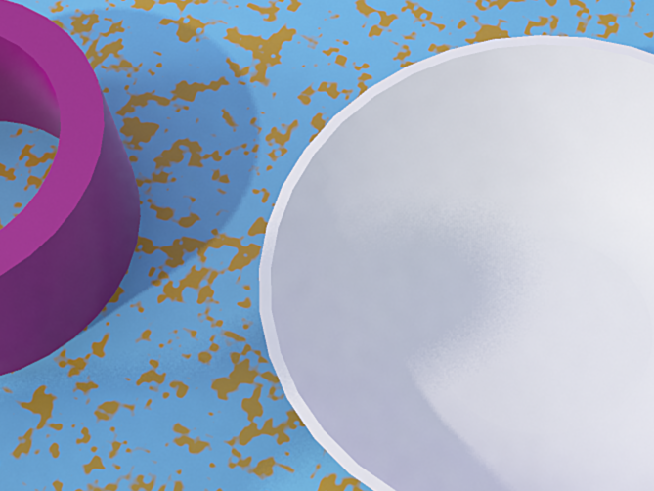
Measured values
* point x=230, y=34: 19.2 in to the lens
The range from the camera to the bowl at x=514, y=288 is 17 in.
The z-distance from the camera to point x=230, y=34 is 19.2 in.
